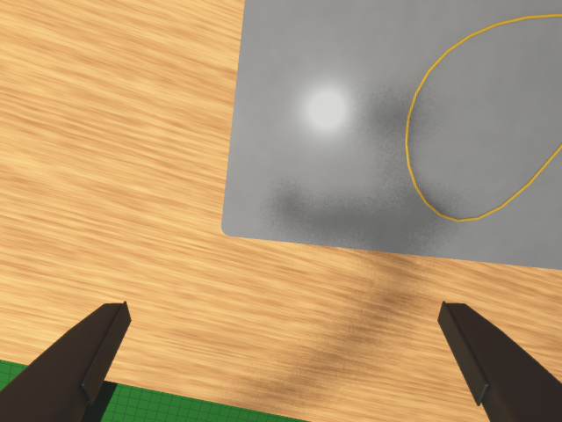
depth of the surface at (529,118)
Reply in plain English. That's 15.7 in.
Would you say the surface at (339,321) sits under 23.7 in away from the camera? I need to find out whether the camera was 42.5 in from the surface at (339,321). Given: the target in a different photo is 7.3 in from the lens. yep
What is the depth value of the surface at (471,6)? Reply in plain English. I'd estimate 14.5 in.
